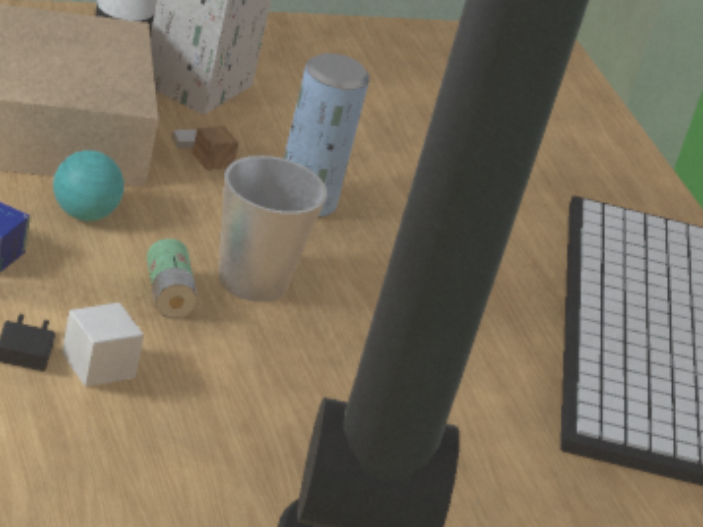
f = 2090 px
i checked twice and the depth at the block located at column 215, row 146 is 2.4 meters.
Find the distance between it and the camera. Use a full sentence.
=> The z-distance from the camera to the block located at column 215, row 146 is 2.4 meters.
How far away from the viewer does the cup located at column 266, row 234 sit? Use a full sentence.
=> The camera is separated from the cup located at column 266, row 234 by 2.159 meters.
